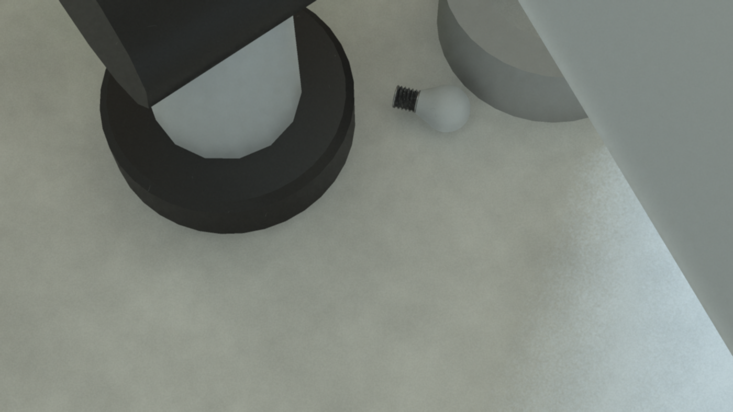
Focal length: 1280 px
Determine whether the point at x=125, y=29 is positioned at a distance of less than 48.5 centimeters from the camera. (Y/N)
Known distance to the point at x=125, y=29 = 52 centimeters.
N.
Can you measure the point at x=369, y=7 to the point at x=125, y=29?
28.7 centimeters.
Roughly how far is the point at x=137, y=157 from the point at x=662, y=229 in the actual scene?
55.2 centimeters.
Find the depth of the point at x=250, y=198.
69.3 centimeters.
